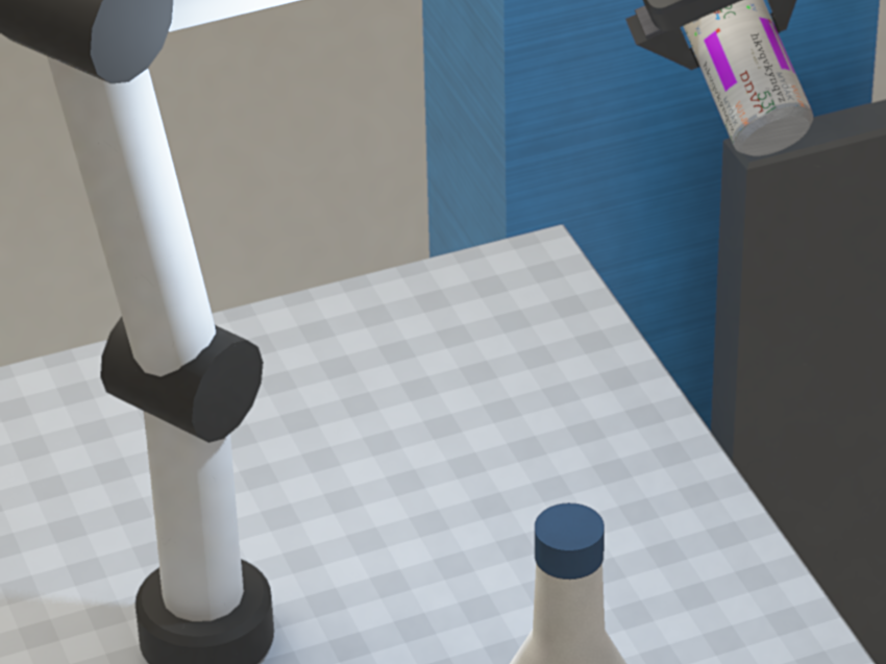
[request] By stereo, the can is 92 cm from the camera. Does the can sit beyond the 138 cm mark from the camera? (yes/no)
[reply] No
